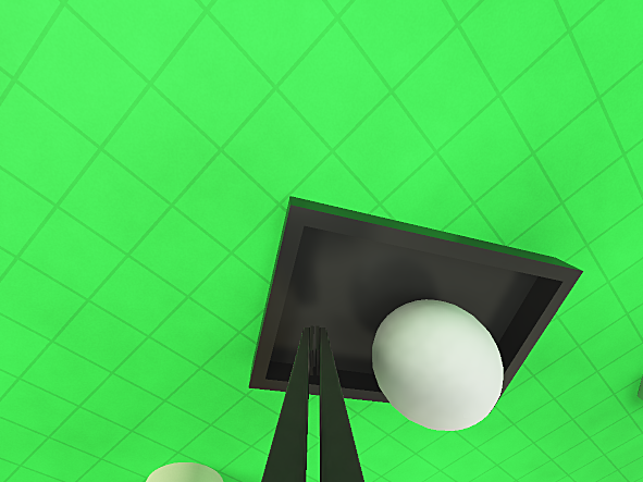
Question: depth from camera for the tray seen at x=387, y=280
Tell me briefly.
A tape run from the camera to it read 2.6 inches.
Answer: The camera sees the tray seen at x=387, y=280 at a depth of 2.6 inches.

